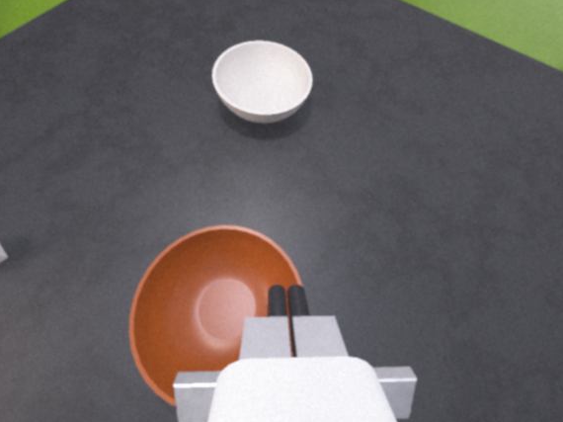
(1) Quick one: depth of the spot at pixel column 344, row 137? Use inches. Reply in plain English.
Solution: In camera coordinates, the spot at pixel column 344, row 137 has a depth of 12.7 inches.
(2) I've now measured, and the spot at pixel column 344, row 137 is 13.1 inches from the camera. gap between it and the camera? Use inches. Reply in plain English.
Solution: Seen from the camera, the spot at pixel column 344, row 137 lies at a depth of 13.1 inches.
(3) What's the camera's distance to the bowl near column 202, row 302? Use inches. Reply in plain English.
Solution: Measured from the camera, the bowl near column 202, row 302 is 9.7 inches away.
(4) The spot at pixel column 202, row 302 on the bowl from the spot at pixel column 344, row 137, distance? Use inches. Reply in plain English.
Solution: The spot at pixel column 202, row 302 on the bowl and the spot at pixel column 344, row 137 are 10.1 inches apart.
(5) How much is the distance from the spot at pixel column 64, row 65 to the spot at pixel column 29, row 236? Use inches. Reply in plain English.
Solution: The vector from the spot at pixel column 64, row 65 to the spot at pixel column 29, row 236 has a length of 9.3 inches.
